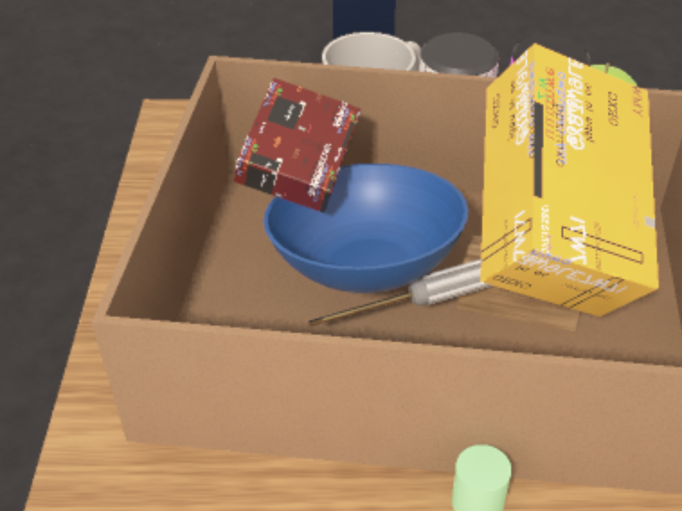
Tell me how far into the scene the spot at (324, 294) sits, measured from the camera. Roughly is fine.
0.73 m

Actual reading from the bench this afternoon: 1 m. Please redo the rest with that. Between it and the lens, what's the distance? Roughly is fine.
1 m

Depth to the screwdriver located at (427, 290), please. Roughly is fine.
0.89 m

